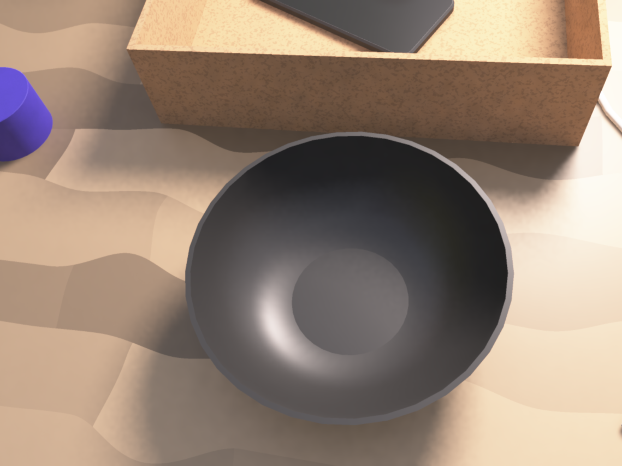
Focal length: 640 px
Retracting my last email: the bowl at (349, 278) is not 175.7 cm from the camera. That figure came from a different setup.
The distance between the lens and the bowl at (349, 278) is 39.5 cm.
